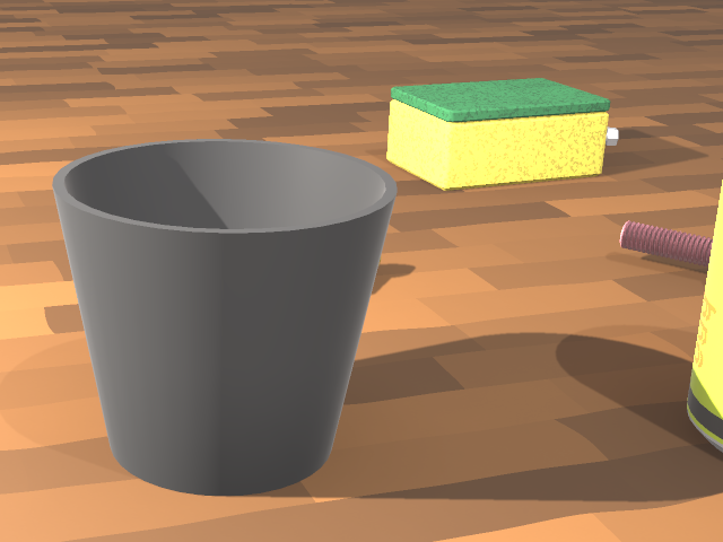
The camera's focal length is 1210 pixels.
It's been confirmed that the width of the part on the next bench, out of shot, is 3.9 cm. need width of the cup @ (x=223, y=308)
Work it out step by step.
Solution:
Distance from the camera ≈ 31.6 cm
Endpoints: (81, 317), (364, 317)
Size in pixels = 364 - 81 = 283 px
Actual size = distance from the camera × size in pixels / focal length = 31.6 × 283 / 1210 = 7.4 cm
